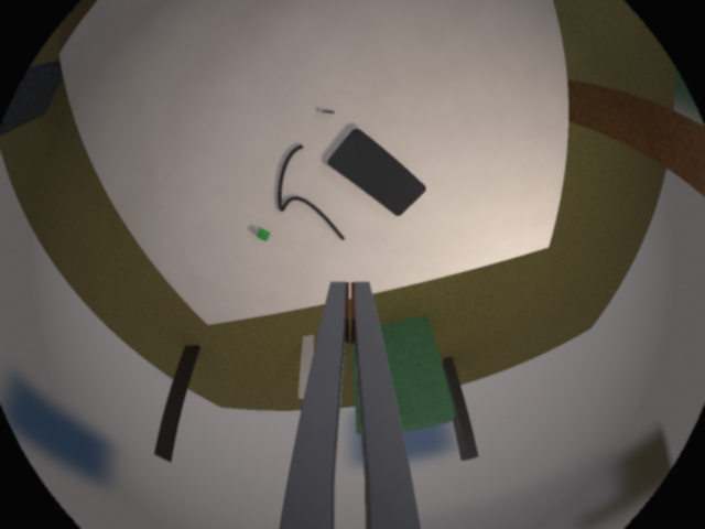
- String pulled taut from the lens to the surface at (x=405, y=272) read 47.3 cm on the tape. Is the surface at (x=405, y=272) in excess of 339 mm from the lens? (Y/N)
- Y.
